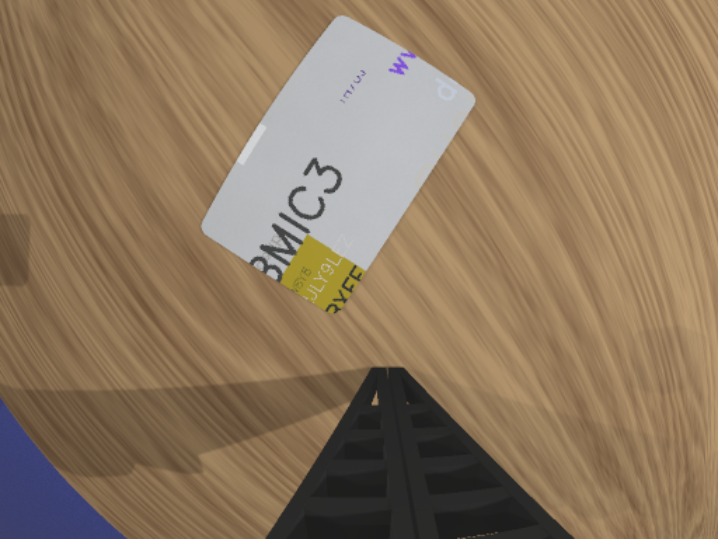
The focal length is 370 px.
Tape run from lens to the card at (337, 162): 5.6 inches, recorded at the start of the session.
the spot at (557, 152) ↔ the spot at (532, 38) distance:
2.2 inches.
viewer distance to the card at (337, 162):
5.6 inches.
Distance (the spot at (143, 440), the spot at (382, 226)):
6.9 inches.
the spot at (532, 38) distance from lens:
5.2 inches.
